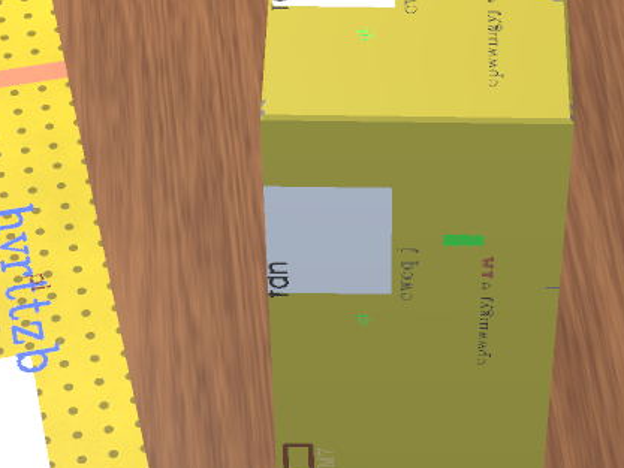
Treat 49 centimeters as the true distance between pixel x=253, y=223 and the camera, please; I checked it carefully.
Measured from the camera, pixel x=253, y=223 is 49 centimeters away.
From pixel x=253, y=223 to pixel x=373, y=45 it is 15 centimeters.
